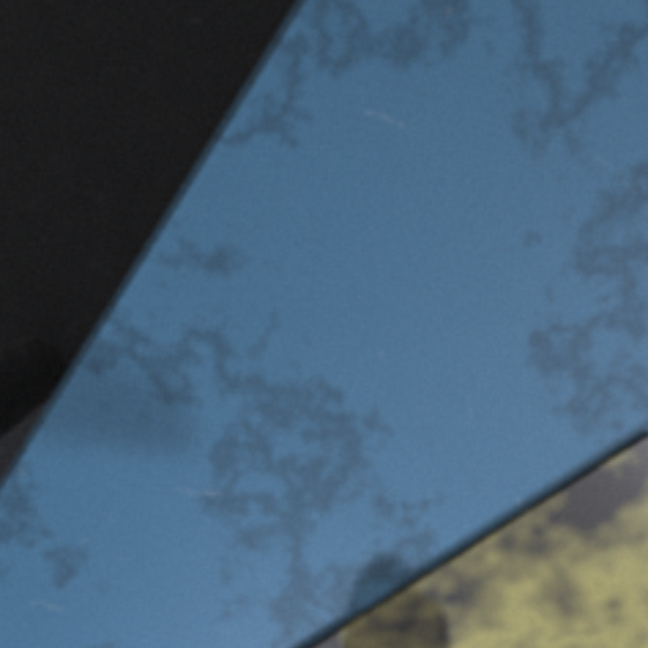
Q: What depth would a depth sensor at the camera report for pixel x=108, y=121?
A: Around 99.9 cm.
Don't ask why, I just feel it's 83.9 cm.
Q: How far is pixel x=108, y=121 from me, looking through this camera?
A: It's 99.9 cm away.
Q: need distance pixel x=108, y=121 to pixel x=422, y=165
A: roughly 89.3 cm
